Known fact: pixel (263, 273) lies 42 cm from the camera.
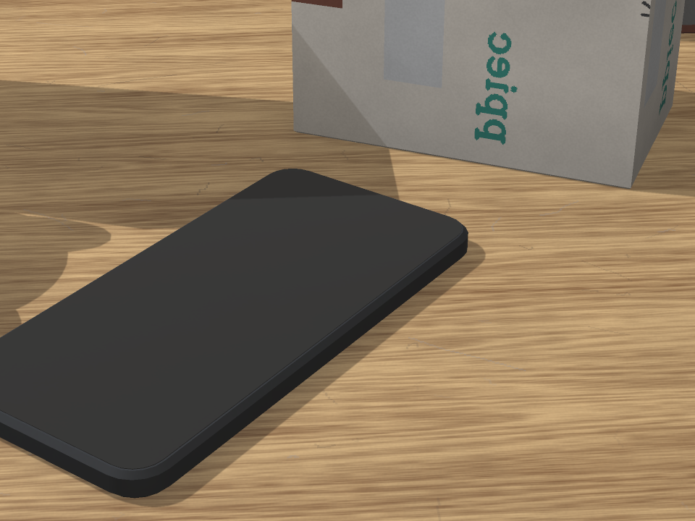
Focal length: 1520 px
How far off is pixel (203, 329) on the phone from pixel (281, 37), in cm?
22.3
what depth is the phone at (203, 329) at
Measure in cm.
39.5
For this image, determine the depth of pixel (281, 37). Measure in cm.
59.1
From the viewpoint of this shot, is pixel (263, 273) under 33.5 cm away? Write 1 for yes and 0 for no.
0
